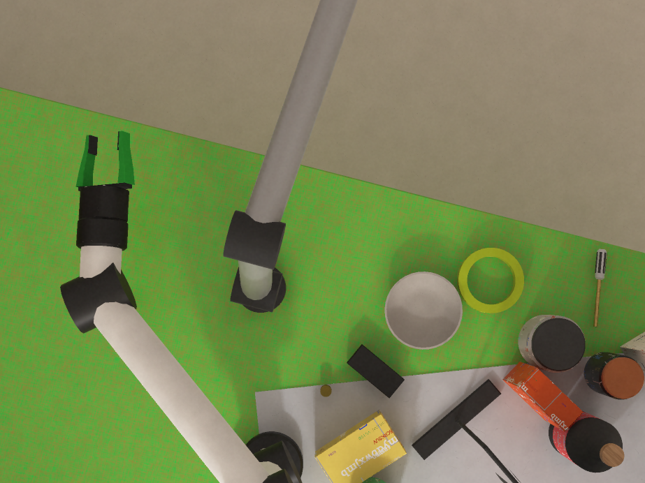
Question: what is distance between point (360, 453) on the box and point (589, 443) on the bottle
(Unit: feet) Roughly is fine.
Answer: 1 foot

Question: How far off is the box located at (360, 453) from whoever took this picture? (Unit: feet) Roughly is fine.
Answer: 7 feet

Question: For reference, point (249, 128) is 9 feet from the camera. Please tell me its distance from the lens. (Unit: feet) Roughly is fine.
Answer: 9 feet

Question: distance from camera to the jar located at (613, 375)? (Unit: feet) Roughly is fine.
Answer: 6 feet

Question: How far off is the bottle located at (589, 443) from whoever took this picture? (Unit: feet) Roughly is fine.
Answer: 6 feet

